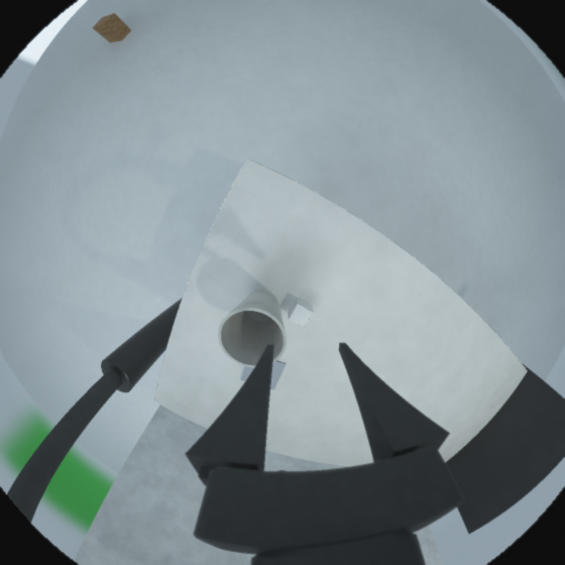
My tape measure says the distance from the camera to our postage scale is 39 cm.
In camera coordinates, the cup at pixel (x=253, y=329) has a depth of 28 cm.
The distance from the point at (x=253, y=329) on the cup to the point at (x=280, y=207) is 16 cm.
